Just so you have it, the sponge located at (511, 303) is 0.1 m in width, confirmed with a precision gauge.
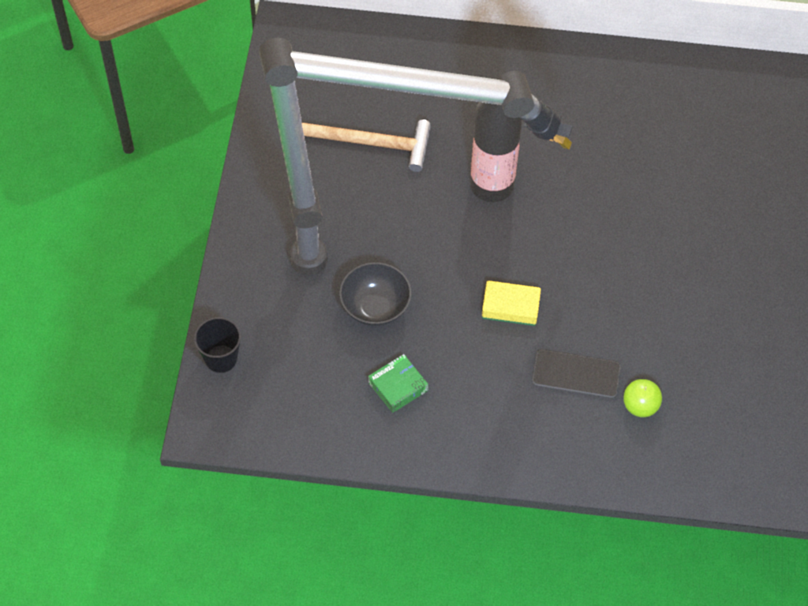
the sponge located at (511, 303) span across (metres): 0.1
